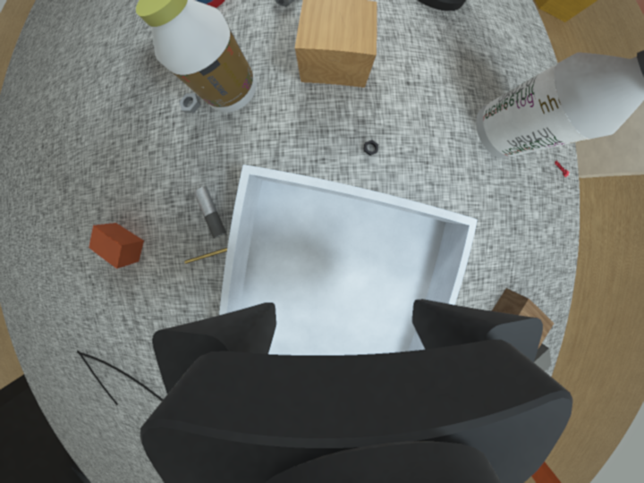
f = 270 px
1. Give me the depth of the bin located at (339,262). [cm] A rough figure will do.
25 centimeters
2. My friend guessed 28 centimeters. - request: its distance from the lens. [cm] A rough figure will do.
25 centimeters
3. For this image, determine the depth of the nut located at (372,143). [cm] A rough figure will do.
24 centimeters
